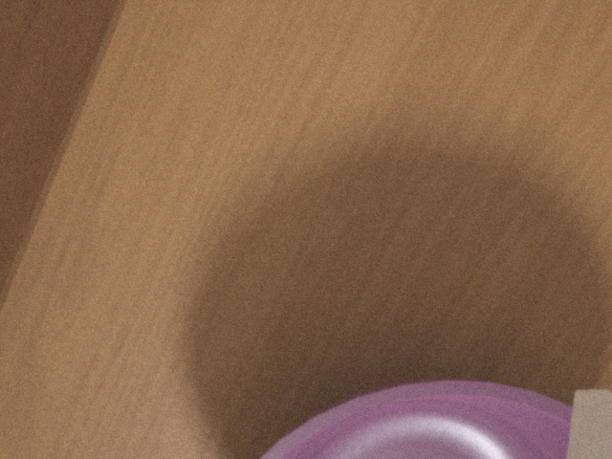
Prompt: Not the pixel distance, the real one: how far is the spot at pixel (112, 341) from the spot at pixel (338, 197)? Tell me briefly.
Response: Around 2.5 inches, point to point.

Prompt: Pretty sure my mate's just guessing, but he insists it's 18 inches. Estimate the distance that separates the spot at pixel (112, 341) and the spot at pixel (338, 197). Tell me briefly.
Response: Approximately 2.5 inches.

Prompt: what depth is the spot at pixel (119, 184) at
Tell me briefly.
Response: I'd estimate 5.6 inches.

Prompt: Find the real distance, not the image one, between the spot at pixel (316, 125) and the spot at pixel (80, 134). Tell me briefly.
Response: Straight line: 2 inches.

